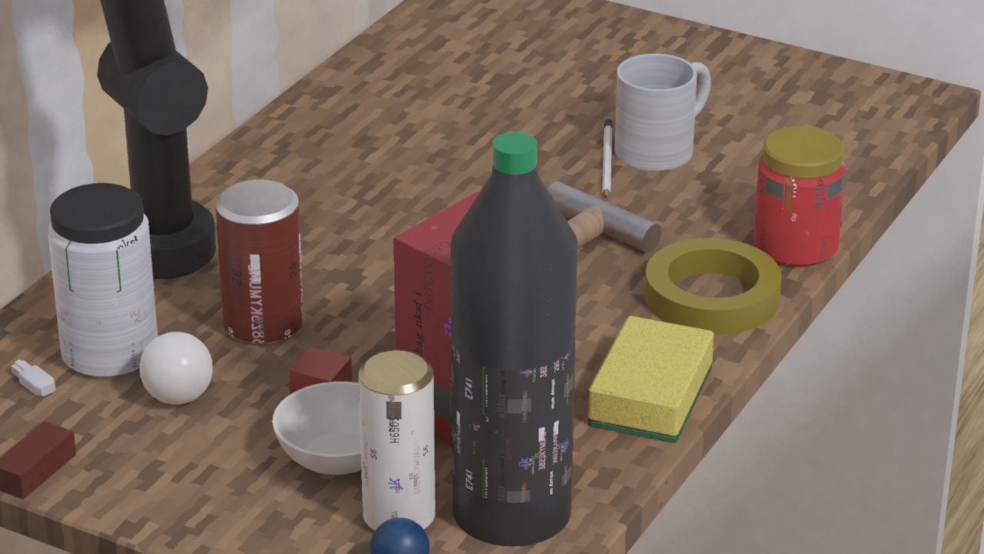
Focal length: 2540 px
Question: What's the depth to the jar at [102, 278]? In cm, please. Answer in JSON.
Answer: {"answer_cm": 197}

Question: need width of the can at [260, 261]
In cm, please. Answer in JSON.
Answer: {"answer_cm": 7}

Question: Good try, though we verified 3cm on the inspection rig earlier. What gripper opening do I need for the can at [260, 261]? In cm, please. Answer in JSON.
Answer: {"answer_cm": 3}

